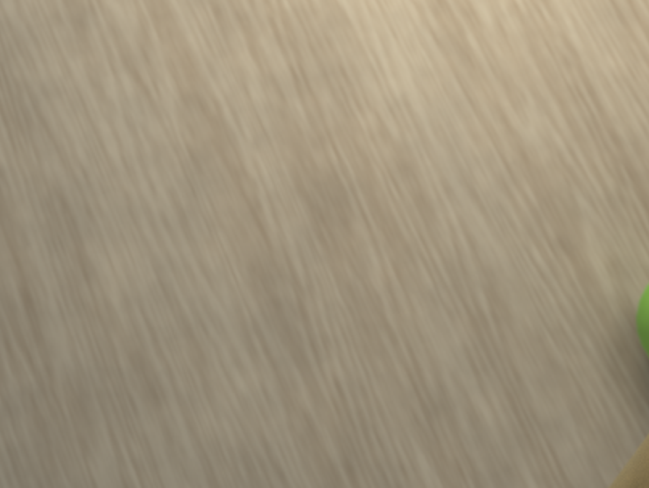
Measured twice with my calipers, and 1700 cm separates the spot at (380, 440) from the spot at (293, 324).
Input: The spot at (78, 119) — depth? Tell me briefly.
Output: 78 cm or so.
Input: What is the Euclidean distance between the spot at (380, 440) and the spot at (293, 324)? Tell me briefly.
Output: 1700 cm can't be right. It looks like about 9 cm.
